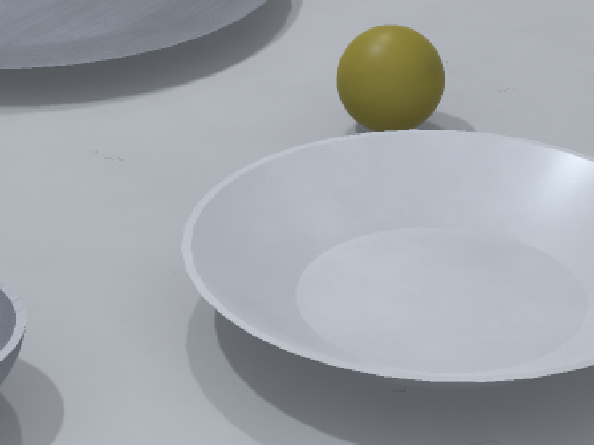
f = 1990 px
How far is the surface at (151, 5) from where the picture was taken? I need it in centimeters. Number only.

89.7

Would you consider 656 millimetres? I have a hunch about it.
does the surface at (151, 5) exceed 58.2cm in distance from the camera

Yes.

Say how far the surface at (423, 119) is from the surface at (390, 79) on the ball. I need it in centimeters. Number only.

2.5

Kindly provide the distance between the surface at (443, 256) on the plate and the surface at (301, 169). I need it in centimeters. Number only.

6.2

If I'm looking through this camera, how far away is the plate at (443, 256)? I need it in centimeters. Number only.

69.3

